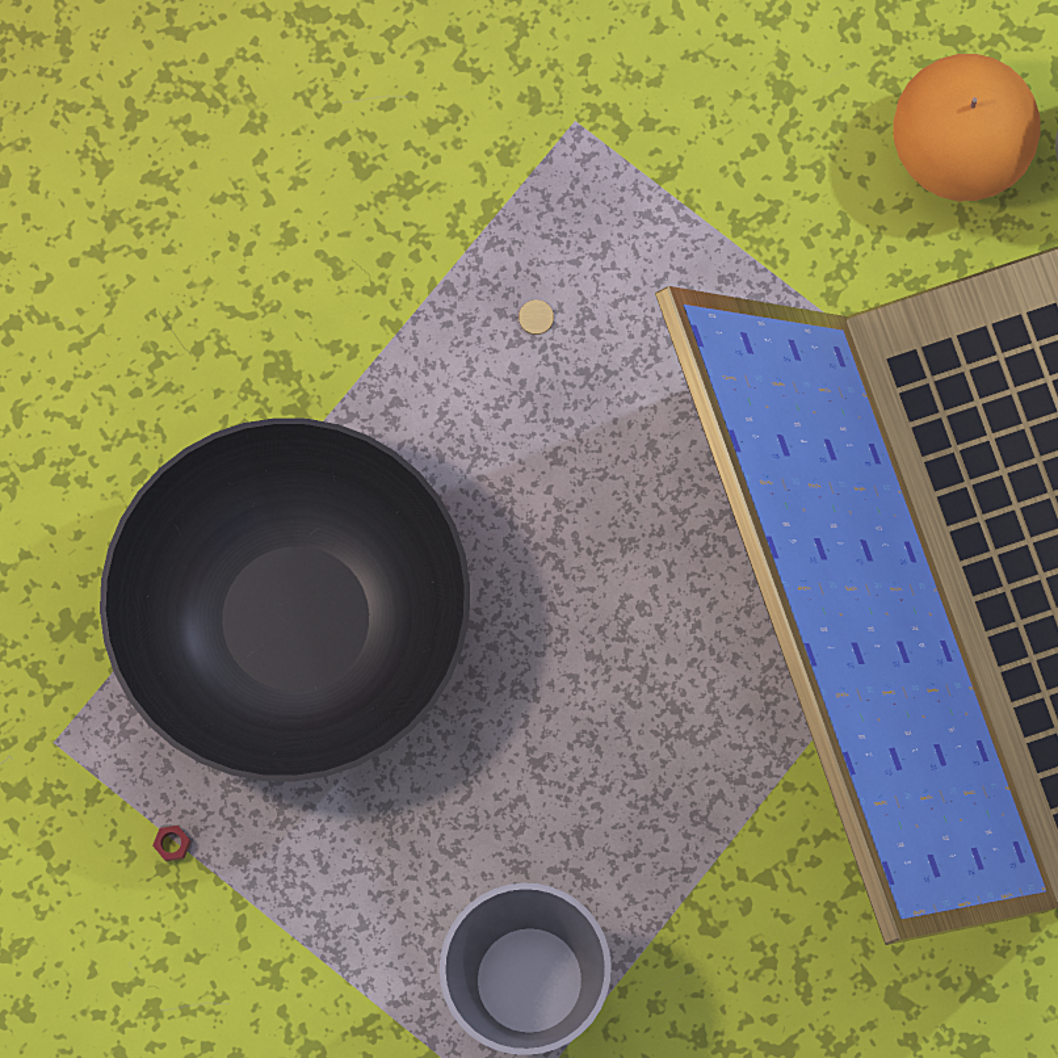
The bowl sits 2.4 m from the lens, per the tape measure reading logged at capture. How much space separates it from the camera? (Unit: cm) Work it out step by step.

Depth ≈ 240.0 cm (your figure)
So the depth is 240.0 cm.
